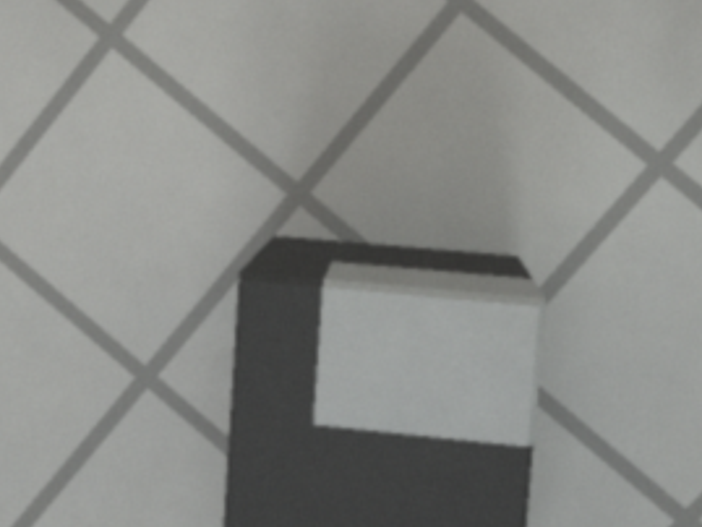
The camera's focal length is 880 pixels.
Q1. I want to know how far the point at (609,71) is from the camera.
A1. 124 millimeters

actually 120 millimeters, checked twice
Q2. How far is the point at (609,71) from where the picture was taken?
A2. 120 millimeters

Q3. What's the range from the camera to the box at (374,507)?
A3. 105 millimeters

